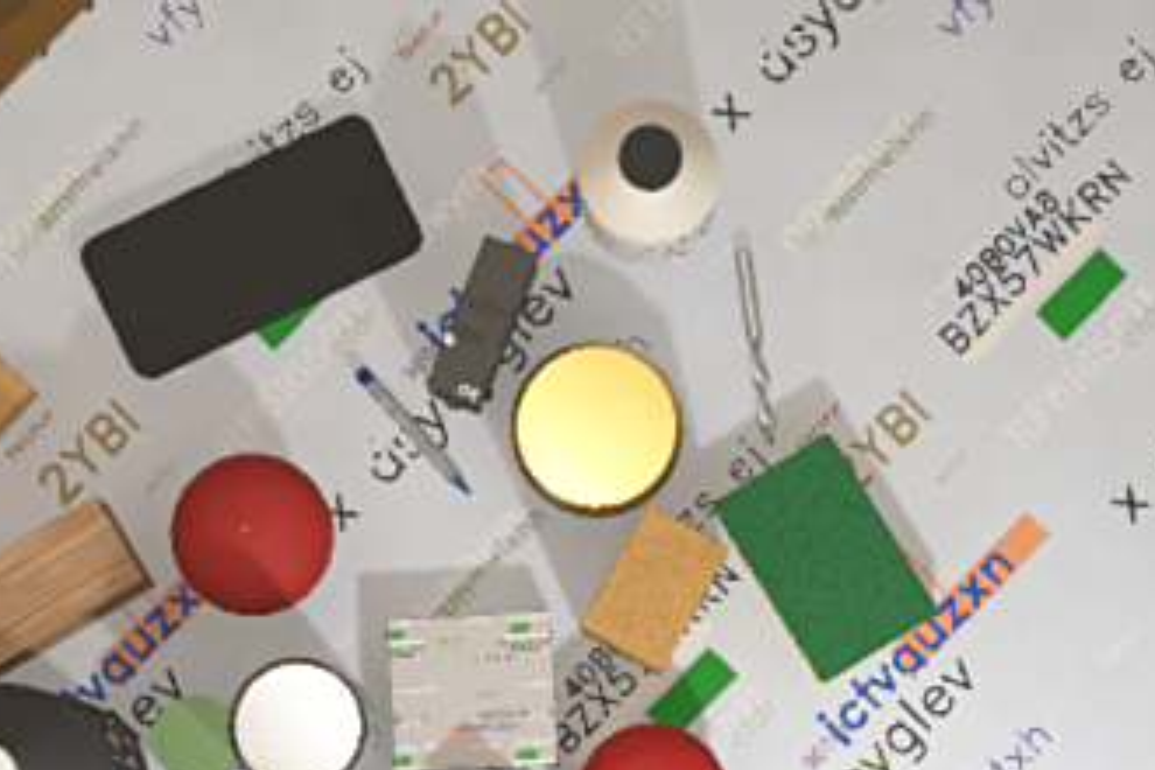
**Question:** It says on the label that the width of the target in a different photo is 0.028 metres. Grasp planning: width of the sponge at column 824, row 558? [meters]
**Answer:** approximately 0.07 metres

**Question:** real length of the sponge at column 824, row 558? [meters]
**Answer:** approximately 0.1 metres

